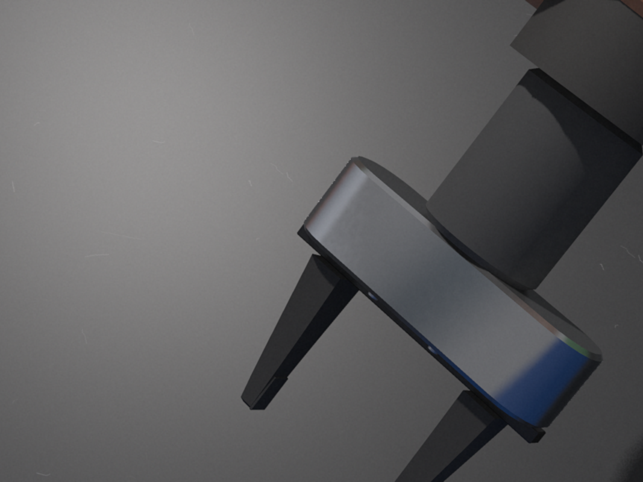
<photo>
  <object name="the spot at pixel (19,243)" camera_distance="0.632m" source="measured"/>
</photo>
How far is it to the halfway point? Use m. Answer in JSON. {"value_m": 0.316}
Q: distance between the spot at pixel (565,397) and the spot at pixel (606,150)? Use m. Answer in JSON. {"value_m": 0.076}
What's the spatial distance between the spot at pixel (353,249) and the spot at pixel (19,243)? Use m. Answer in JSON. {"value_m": 0.233}
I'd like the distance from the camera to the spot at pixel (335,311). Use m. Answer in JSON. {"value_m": 0.475}
